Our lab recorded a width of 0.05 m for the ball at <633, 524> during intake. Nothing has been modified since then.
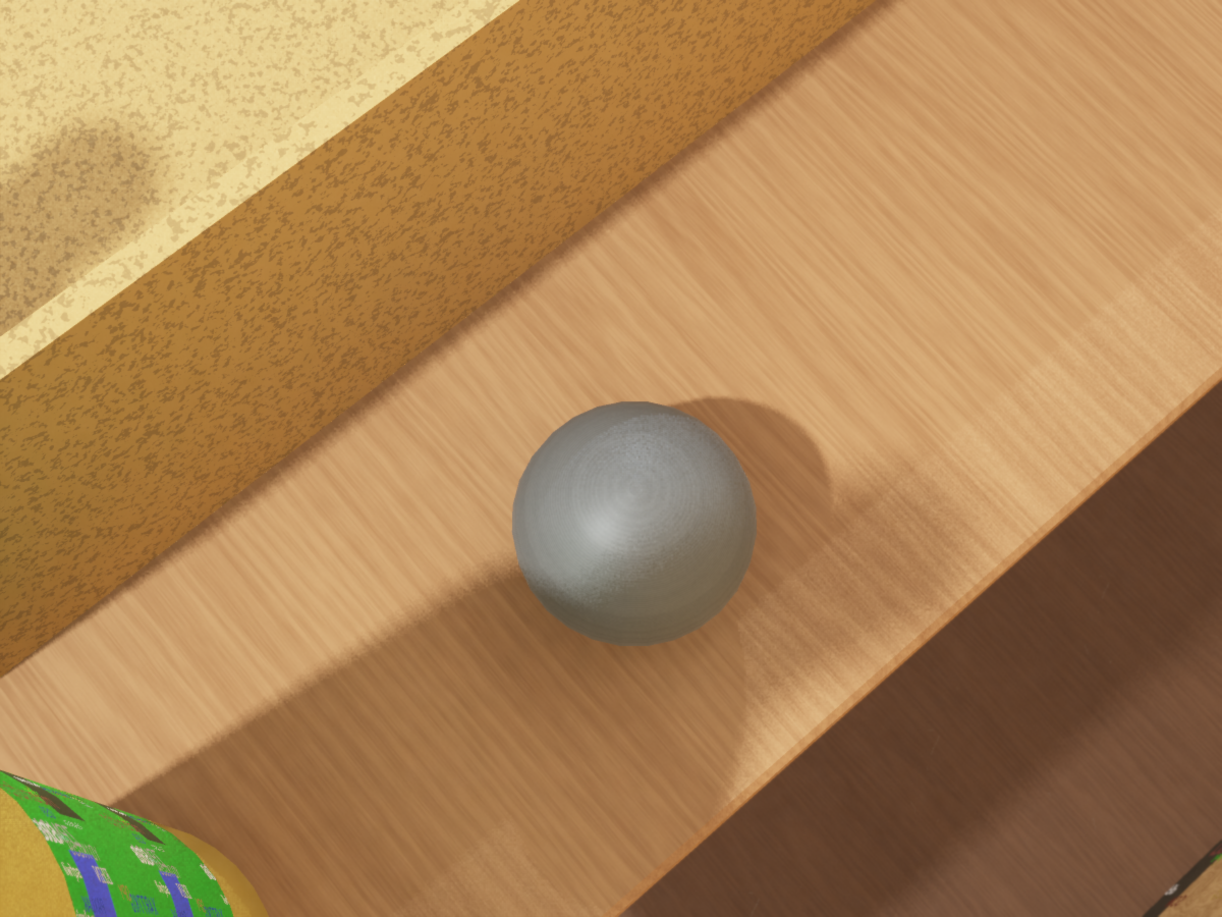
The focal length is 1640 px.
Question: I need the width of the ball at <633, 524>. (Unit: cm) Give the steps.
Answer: Actual size: about 5.0 cm, as given
No estimate is needed, so the answer is 5.0 cm.
